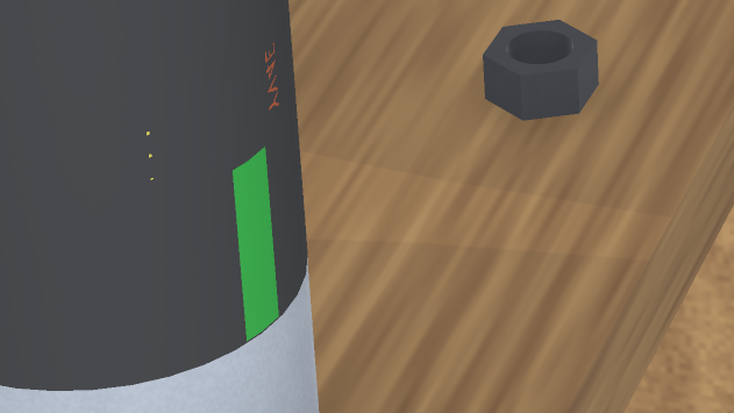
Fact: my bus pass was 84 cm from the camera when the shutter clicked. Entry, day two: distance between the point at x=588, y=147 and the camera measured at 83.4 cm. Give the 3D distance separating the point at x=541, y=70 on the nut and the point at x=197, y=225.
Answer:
14.6 cm
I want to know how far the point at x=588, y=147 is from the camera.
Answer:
83.4 cm
